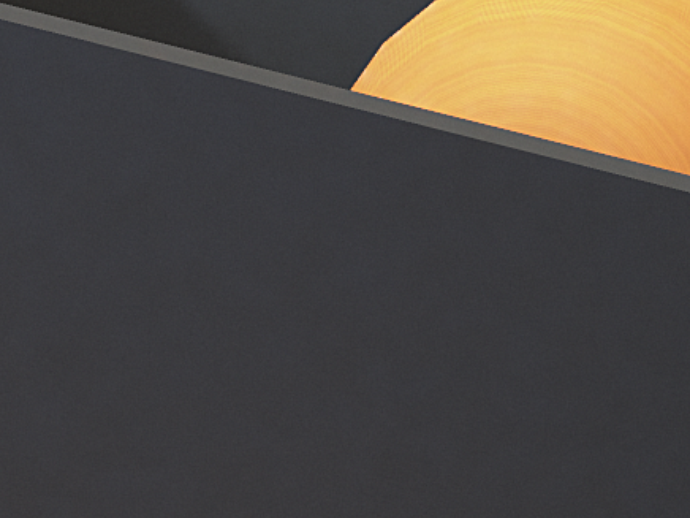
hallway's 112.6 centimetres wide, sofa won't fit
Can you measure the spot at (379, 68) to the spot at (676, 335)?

Looks like 17.1 centimetres.

